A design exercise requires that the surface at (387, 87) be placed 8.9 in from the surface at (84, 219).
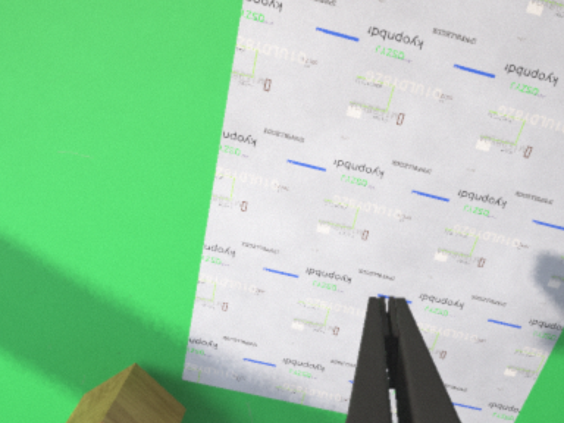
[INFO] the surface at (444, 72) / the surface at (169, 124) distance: 5.3 in.
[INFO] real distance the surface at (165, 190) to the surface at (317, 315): 4.3 in.
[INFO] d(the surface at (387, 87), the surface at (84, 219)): 6.9 in.
